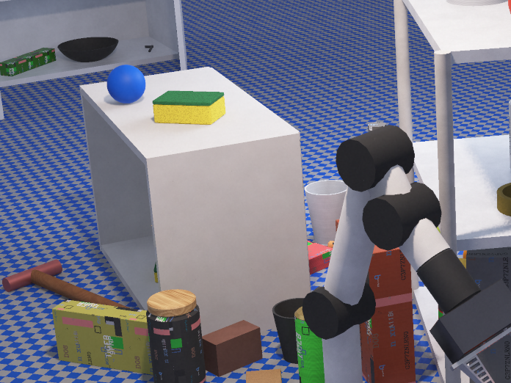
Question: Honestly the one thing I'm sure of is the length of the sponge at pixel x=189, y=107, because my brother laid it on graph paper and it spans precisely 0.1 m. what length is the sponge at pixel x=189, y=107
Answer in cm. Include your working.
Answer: Physical span ≈ 10.0 cm (given)
Answer: 10.0 cm
